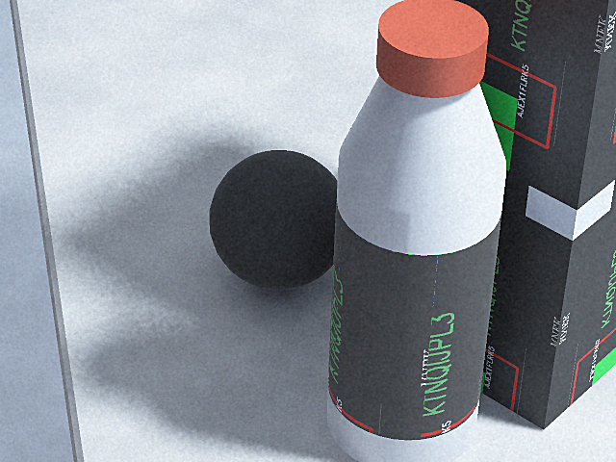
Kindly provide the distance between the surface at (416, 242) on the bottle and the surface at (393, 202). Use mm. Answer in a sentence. A straight line from the surface at (416, 242) on the bottle to the surface at (393, 202) would be 14mm long.
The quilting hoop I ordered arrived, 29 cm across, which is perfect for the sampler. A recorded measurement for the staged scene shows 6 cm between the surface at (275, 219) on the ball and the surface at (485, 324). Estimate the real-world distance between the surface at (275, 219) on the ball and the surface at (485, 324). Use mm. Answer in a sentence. The vector from the surface at (275, 219) on the ball to the surface at (485, 324) has a length of 60mm.
